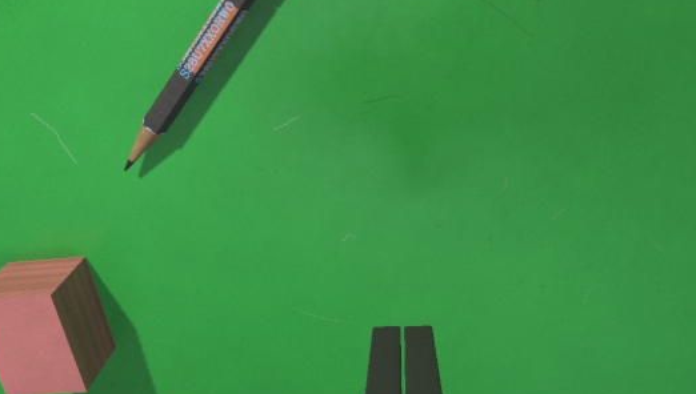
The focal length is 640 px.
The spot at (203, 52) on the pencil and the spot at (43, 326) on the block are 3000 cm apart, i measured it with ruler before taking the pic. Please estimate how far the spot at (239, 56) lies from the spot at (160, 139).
Around 4.1 cm, point to point.
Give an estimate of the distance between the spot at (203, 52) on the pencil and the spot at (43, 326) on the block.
That 3000 cm doesn't fit this picture. I'd estimate 11 cm.
